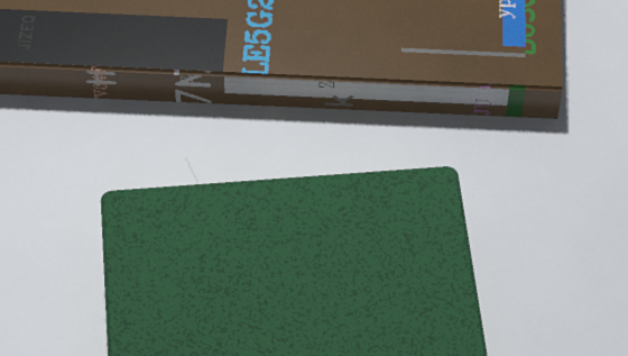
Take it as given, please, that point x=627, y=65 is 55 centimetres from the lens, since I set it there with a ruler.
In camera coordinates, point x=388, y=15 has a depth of 54 centimetres.
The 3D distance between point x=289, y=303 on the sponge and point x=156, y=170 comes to 7 centimetres.
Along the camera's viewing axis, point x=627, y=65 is 55 centimetres out.
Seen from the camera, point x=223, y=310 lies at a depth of 48 centimetres.
